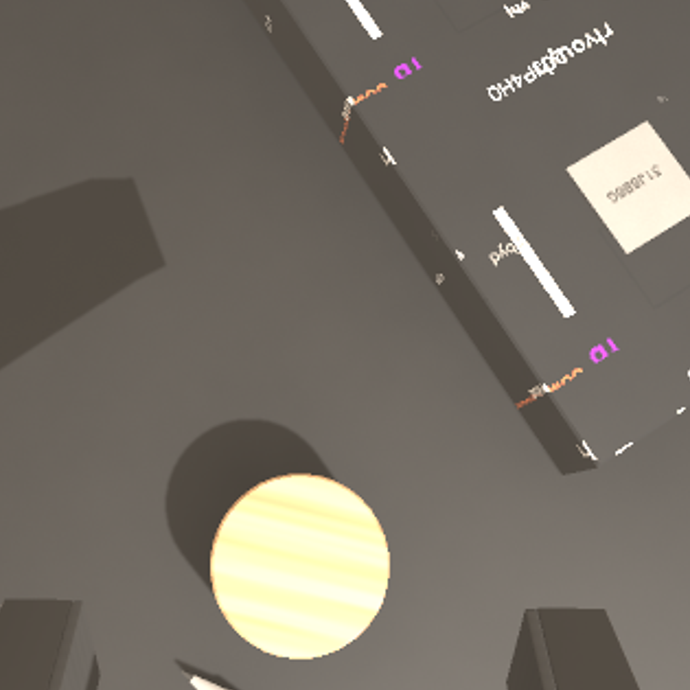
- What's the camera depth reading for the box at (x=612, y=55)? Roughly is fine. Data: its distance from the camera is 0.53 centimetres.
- 0.53 centimetres can't be right. It looks like about 27 centimetres.
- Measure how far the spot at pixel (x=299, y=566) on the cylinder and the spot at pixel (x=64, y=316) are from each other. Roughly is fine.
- about 10 centimetres
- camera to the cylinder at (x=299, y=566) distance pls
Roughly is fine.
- about 23 centimetres
